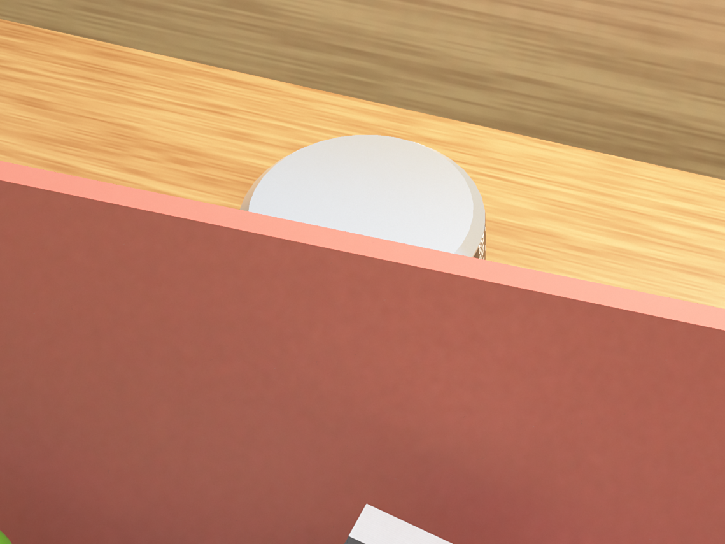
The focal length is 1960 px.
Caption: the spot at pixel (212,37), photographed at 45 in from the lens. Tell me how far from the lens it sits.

45 in.

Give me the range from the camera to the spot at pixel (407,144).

Around 34.4 in.

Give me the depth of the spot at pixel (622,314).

Around 18.8 in.

